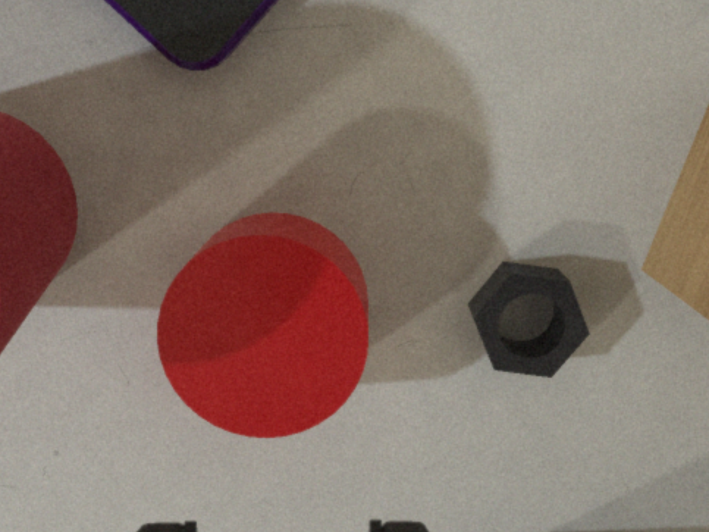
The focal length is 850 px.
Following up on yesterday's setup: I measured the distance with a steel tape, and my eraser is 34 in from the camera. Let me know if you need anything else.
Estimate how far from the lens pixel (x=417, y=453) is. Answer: around 9.4 in
